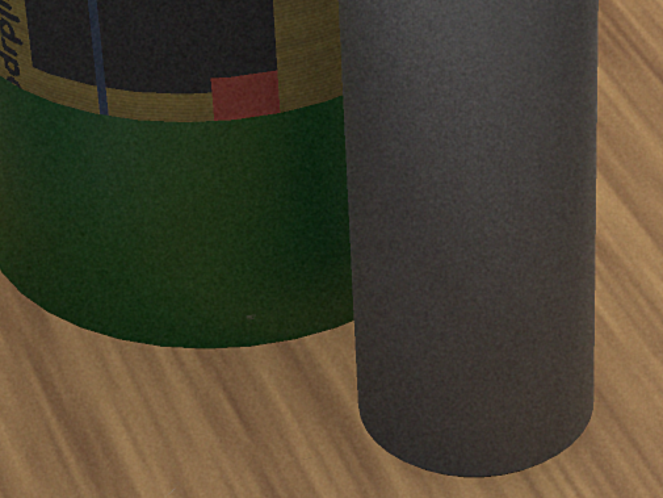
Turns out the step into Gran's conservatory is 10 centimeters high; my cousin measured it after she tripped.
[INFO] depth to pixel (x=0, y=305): 45 centimeters
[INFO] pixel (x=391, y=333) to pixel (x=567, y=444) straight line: 3 centimeters
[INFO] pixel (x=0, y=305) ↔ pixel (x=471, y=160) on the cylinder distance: 10 centimeters
